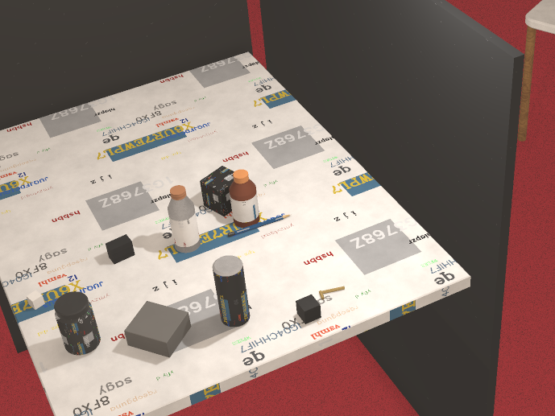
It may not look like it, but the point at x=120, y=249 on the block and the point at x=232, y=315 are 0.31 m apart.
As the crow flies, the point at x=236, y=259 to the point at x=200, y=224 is 0.31 m.
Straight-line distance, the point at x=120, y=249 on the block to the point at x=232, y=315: 0.31 m.
